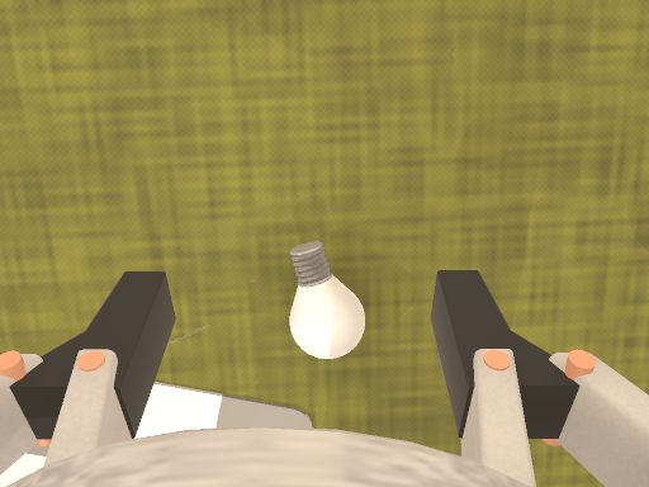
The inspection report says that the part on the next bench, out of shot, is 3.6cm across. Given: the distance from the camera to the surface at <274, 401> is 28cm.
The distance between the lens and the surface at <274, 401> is 28cm.
